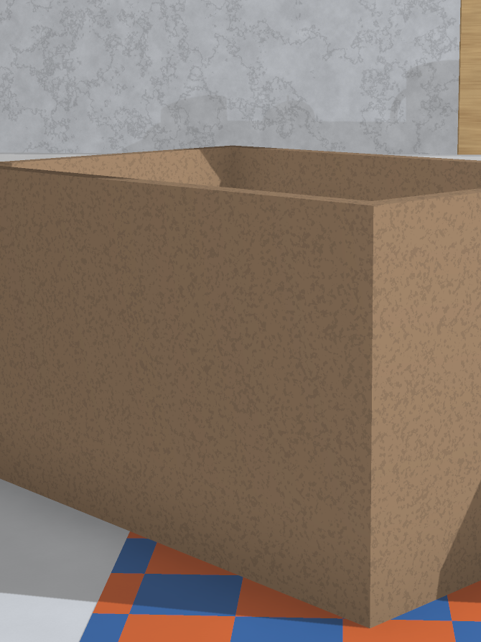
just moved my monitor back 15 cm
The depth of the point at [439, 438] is 55 cm.
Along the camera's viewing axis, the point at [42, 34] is 410 cm out.
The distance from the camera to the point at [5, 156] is 126 cm.
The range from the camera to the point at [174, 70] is 397 cm.
